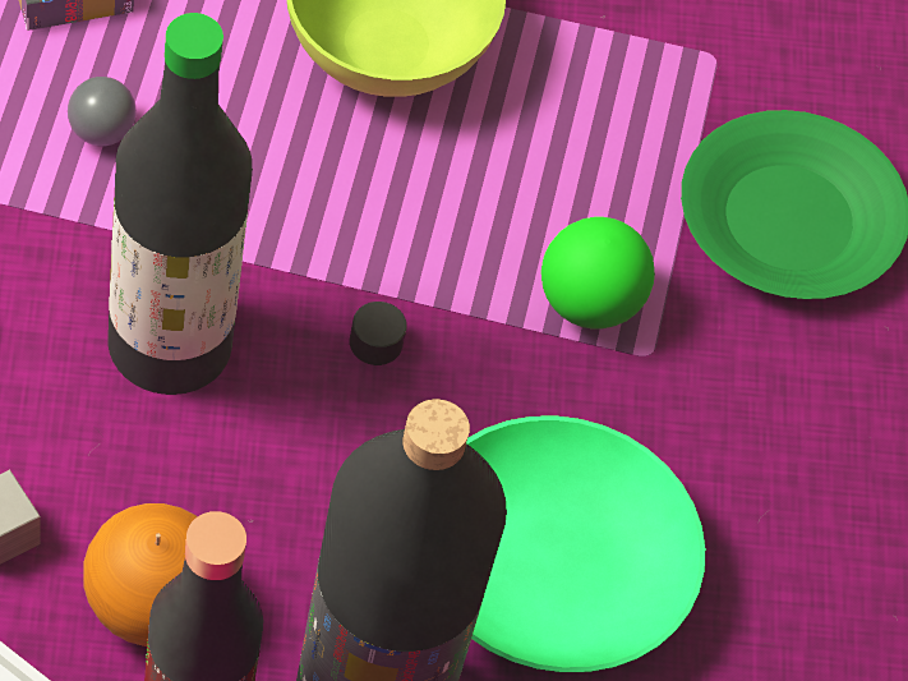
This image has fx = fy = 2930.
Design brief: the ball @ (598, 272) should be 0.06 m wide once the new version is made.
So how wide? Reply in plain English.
The span of the ball @ (598, 272) from edge to edge is 0.07 m.
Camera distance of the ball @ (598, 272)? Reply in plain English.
The ball @ (598, 272) sits 1.74 m from the camera.
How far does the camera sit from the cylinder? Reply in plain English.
Relative to the camera, the cylinder sits at a depth of 1.77 m.
